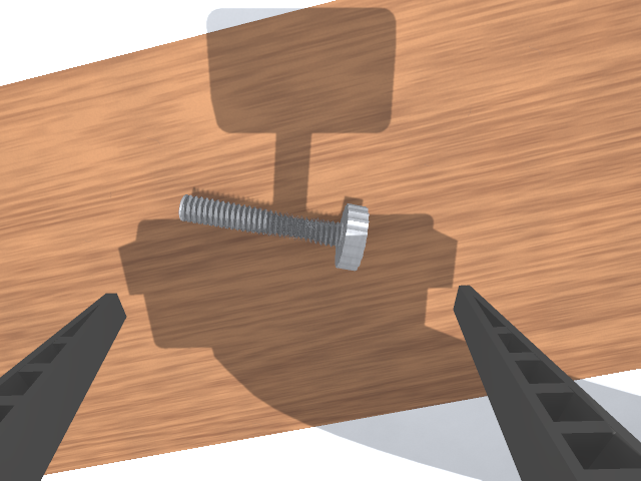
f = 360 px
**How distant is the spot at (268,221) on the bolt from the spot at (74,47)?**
0.106 m.

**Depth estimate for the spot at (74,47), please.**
0.148 m.

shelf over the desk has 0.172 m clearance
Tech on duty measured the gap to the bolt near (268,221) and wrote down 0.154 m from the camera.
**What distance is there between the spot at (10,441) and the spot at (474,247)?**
0.177 m.

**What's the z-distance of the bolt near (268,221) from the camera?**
0.154 m.

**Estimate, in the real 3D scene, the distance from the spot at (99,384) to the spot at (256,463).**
0.104 m.

